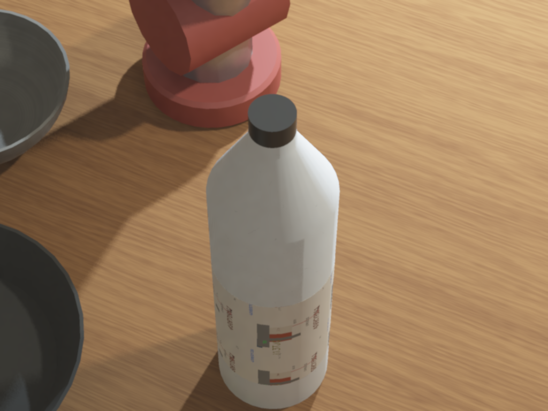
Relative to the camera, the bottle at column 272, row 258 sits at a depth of 81 cm.
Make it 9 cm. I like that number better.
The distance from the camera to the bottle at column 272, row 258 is 81 cm.
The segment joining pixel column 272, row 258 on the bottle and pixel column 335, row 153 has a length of 34 cm.
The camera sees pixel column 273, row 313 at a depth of 87 cm.
